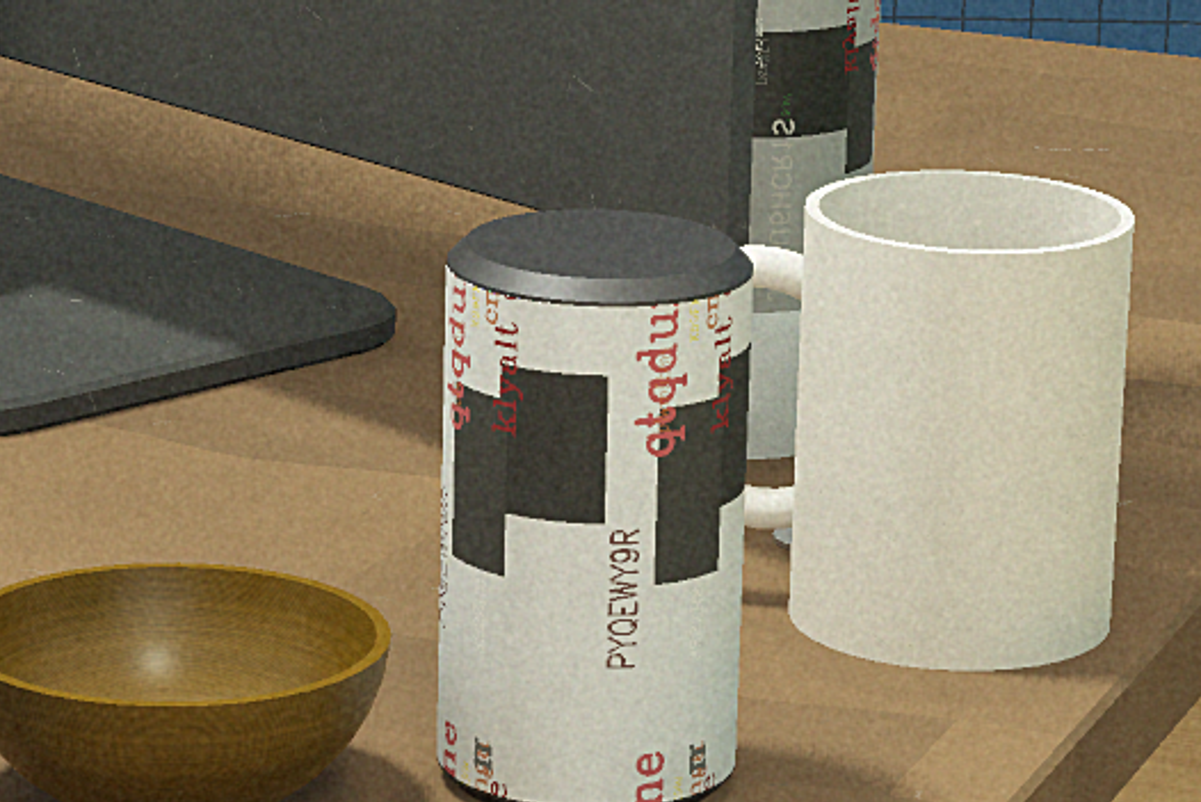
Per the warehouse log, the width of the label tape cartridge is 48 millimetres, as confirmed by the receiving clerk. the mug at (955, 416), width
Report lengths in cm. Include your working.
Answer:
Distance ≈ 129.8 cm
Opposite edges: (798, 420), (1119, 420)
Apparent size = 1119 − 798 = 321 px
Focal length ≈ 5490 px
Physical size = distance × apparent size / focal length = 129.8 × 321 / 5490 = 7.6 cm
